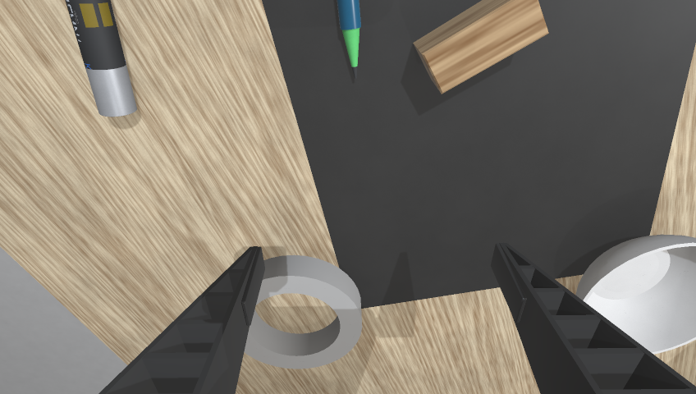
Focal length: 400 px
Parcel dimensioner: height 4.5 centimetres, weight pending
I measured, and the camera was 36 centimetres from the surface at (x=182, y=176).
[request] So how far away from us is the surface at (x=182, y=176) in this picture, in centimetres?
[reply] 36 centimetres
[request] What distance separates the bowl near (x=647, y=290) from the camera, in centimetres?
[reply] 43.2 centimetres
